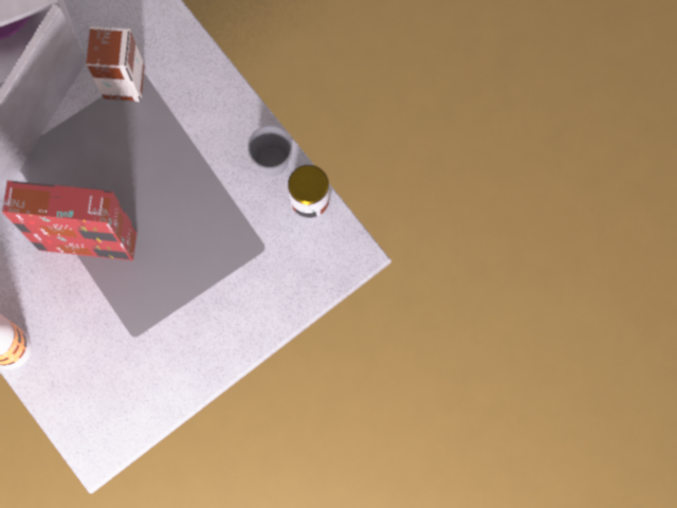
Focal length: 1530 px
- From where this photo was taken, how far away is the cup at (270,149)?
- about 2.84 m
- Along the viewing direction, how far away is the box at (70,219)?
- about 2.51 m
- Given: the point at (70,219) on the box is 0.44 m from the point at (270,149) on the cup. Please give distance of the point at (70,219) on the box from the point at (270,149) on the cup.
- 0.44 m
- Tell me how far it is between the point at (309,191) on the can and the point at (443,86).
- about 0.92 m
